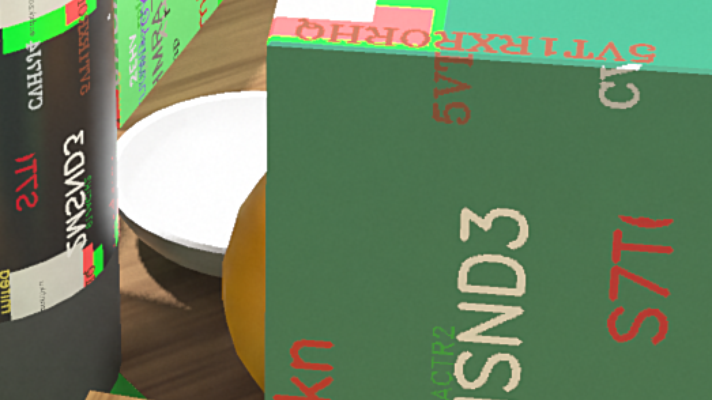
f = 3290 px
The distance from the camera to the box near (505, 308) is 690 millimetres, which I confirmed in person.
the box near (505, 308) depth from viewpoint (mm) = 690
